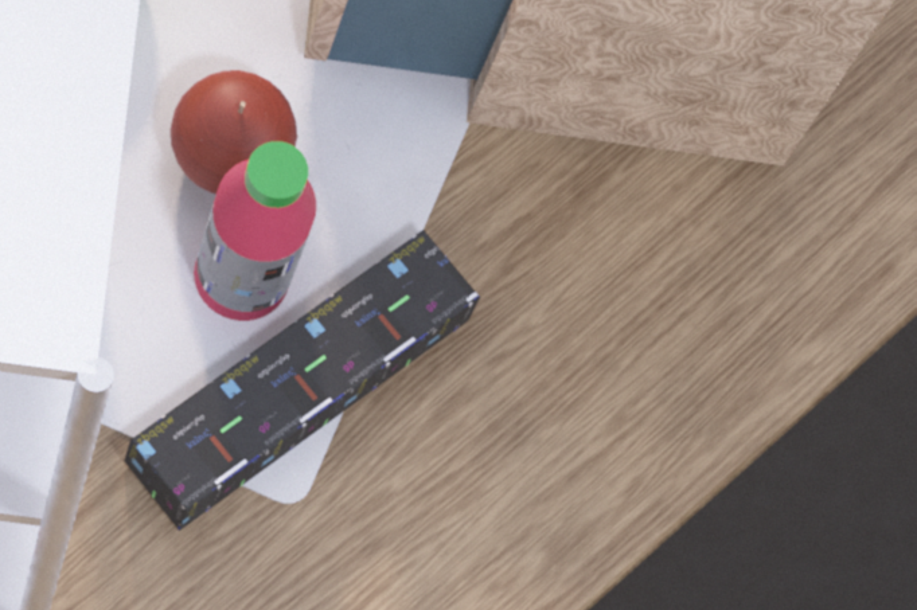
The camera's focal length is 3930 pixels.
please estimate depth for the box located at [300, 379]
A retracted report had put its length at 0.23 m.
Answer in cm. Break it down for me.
Actual size ~ 19.8 cm
Endpoints: (148, 490), (453, 267)
Size in the image = sqrt((453 - 148)**2 + (490 - 267)**2) = 378 px
Distance from the camera = focal length * actual size / size in the image = 3930 * 19.8 / 378 = 205.9 cm
